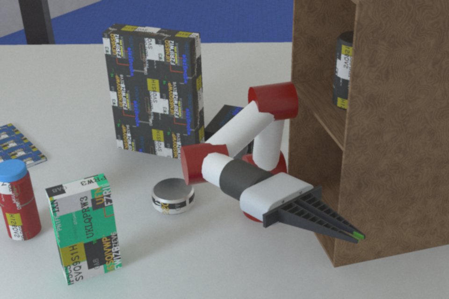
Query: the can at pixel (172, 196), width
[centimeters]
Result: About 8.2 centimetres.
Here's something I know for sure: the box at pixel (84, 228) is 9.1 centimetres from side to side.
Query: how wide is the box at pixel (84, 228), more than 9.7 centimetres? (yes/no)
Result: no
